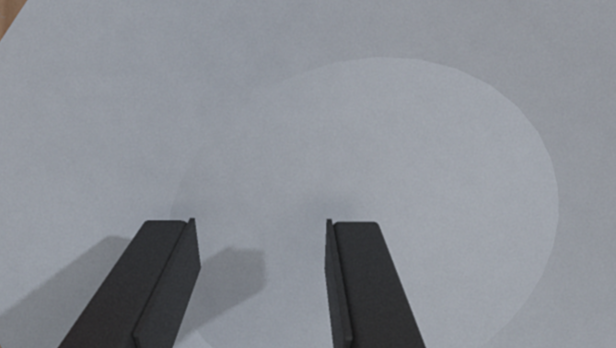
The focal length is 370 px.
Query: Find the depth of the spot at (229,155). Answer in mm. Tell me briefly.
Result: Approximately 117 mm.
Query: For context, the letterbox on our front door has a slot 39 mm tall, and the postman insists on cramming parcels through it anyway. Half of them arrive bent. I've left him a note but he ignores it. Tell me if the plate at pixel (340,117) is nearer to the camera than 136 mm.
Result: Yep.
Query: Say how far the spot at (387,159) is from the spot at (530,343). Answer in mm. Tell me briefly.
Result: Somewhere around 106 mm.
